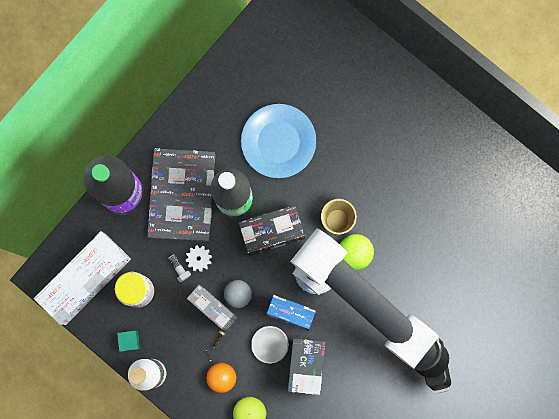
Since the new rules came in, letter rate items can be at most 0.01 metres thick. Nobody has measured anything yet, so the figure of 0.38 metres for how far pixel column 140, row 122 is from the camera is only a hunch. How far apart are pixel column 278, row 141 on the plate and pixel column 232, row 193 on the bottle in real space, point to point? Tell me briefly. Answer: About 0.28 metres, straight-line.
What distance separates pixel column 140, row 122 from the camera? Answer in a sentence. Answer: I'd estimate 3.42 metres.
